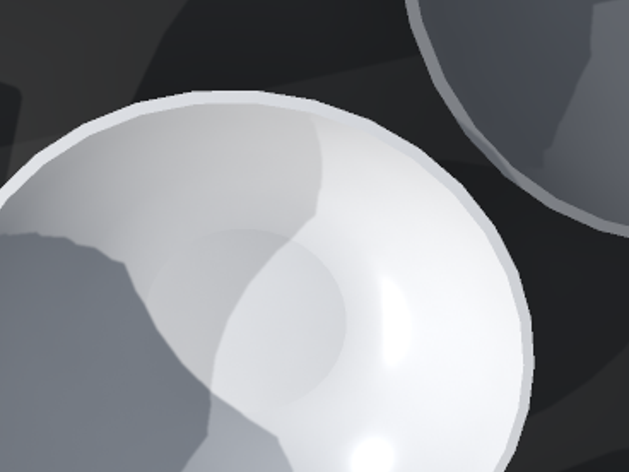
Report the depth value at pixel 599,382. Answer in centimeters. 26.9 cm
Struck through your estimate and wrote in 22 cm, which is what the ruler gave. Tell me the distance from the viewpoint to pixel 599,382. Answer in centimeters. 22 cm
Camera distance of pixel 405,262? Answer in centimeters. 19.4 cm
